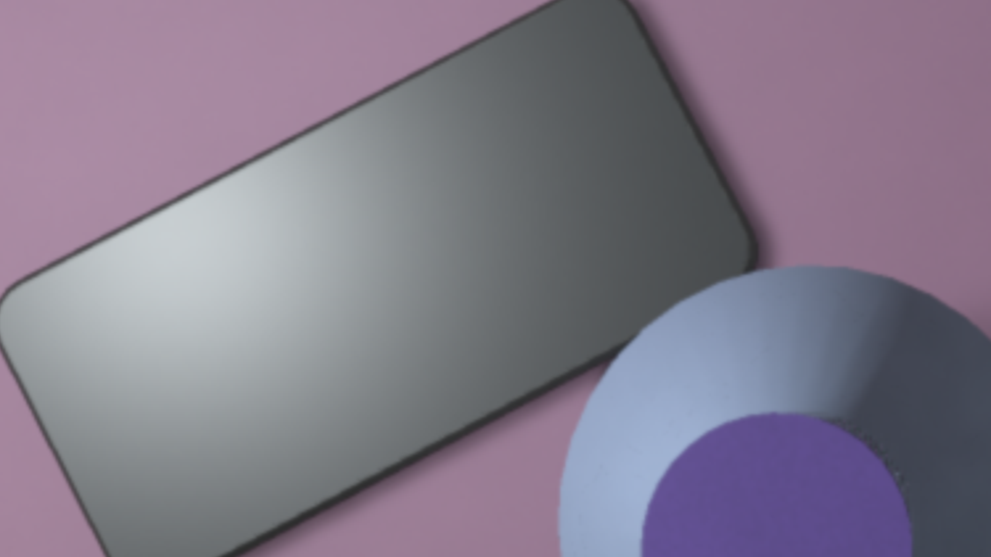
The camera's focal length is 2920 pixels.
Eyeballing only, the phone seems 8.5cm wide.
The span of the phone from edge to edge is 7.3cm.
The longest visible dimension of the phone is 15.1cm.
